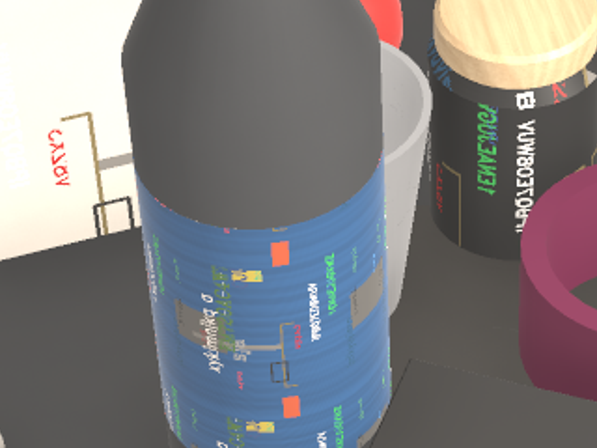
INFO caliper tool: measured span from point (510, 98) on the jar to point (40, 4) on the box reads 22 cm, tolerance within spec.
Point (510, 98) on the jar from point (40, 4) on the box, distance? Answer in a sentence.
A string stretched from point (510, 98) on the jar to point (40, 4) on the box would measure 22 cm.
